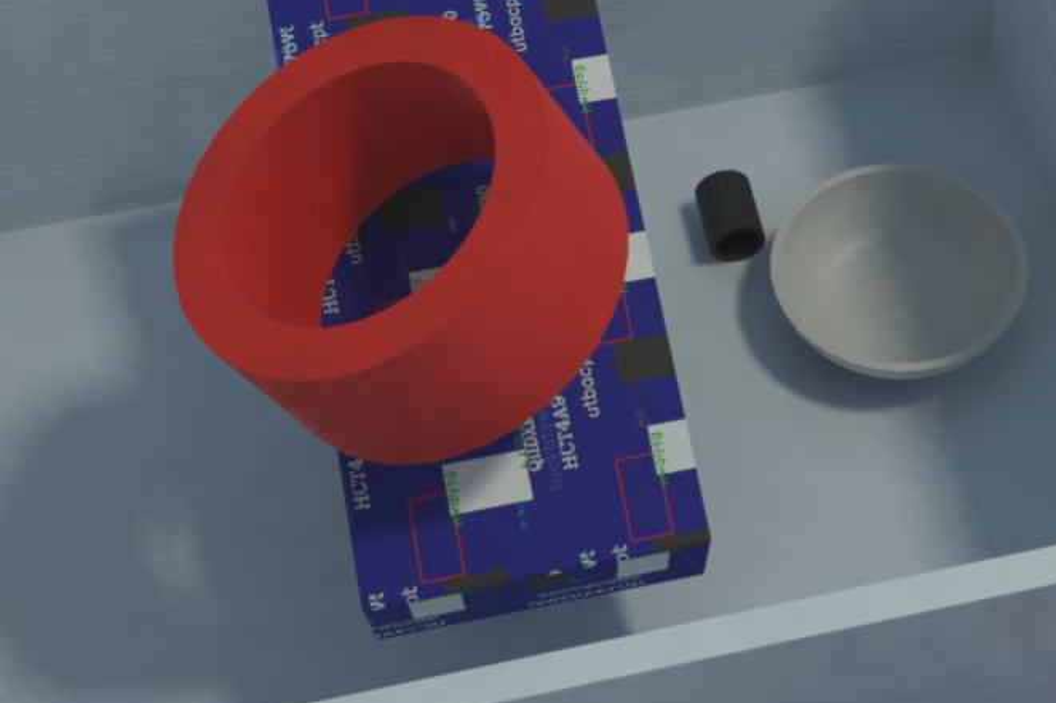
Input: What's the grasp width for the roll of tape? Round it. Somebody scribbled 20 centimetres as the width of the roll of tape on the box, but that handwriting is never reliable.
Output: 10 centimetres
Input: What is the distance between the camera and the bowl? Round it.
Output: 72 centimetres
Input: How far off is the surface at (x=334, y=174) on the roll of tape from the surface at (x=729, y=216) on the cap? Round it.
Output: 17 centimetres
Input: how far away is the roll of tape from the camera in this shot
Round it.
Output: 58 centimetres
